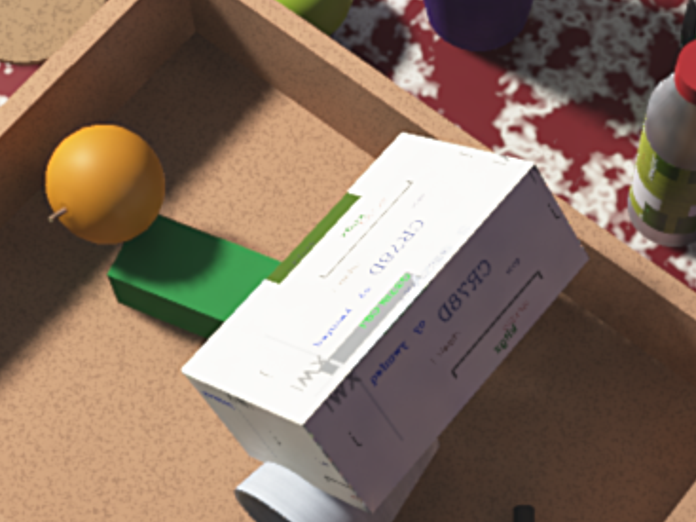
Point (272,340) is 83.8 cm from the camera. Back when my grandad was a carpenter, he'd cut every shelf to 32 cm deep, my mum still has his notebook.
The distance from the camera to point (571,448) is 92.6 cm.
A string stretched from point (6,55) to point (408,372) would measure 34.9 cm.
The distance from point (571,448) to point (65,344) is 26.7 cm.
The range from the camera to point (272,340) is 83.8 cm.
